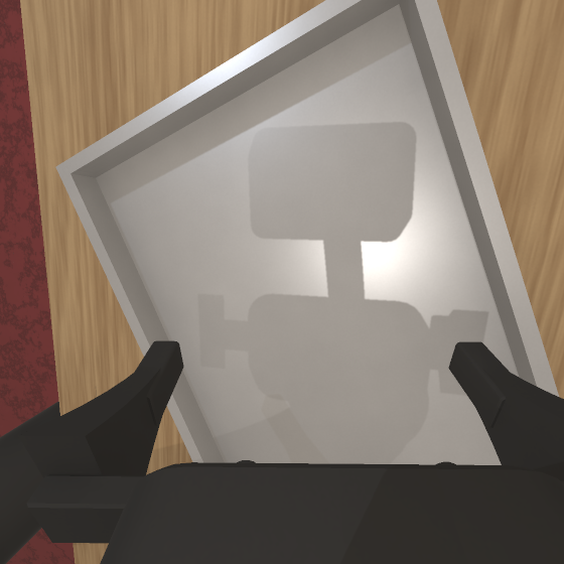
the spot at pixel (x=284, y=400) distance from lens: 147 mm
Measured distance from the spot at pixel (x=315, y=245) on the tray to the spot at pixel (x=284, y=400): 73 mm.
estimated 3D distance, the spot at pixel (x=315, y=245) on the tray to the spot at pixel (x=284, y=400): 73 mm
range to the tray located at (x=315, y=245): 122 mm
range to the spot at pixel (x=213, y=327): 140 mm
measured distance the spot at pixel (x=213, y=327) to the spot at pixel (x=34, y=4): 161 mm
